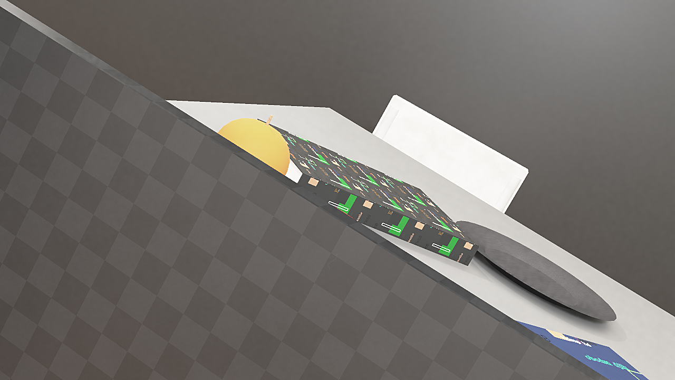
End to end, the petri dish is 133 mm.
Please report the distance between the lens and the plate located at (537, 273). around 1438 mm
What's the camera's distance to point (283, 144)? around 1061 mm
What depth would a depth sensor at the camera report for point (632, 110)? around 4043 mm
